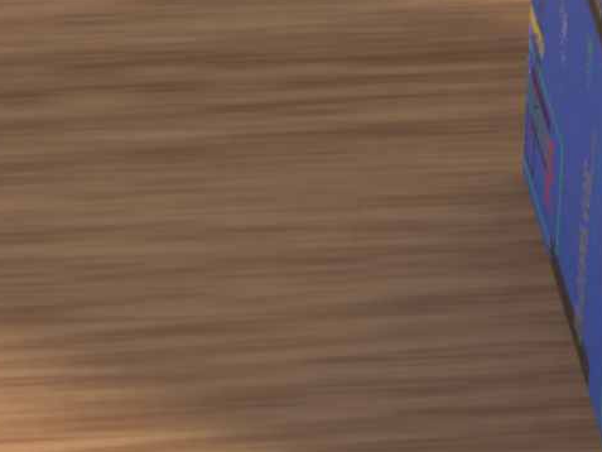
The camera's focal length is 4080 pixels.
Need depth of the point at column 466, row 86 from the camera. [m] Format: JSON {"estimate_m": 0.643}
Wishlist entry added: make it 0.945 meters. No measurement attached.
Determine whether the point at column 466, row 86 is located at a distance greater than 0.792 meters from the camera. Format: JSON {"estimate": false}
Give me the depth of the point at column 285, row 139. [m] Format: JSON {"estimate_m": 0.634}
